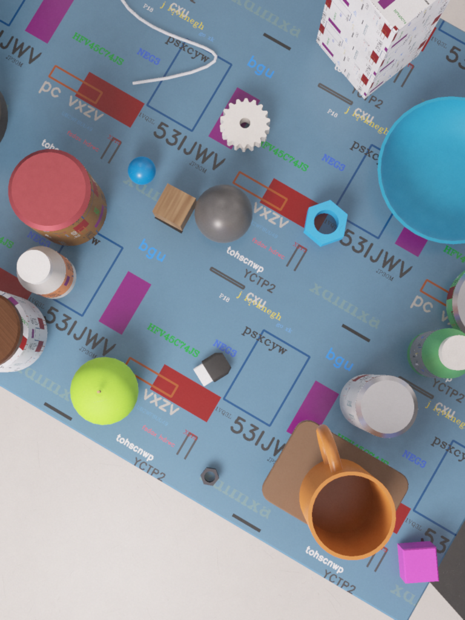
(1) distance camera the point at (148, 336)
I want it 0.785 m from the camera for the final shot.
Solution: About 0.931 m.
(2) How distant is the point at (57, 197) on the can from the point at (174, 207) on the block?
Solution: About 0.126 m.
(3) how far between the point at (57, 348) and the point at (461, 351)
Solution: About 0.391 m.
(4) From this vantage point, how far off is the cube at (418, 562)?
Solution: About 0.884 m.
